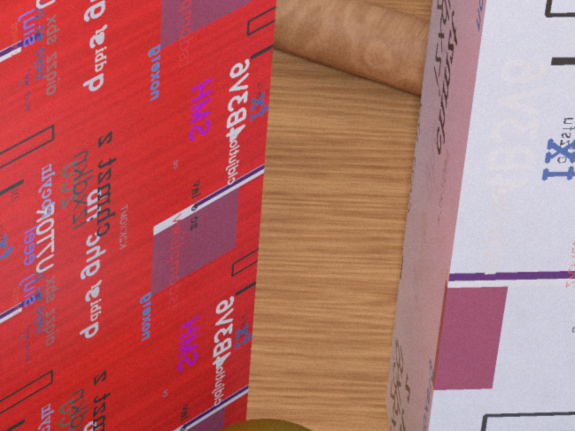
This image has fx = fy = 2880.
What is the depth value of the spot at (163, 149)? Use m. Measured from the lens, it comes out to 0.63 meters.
0.63

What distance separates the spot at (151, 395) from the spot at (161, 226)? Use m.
0.054

